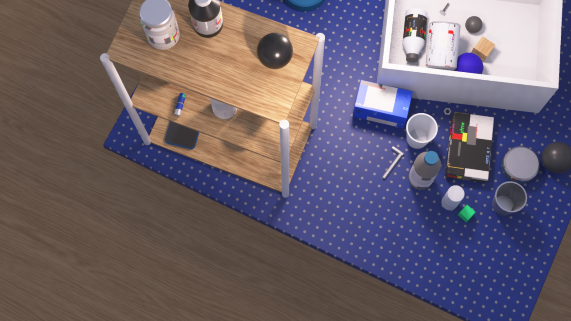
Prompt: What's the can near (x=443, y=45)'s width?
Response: 0.07m

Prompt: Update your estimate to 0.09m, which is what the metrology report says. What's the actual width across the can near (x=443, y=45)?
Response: 0.09m

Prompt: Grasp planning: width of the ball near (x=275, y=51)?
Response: 0.08m

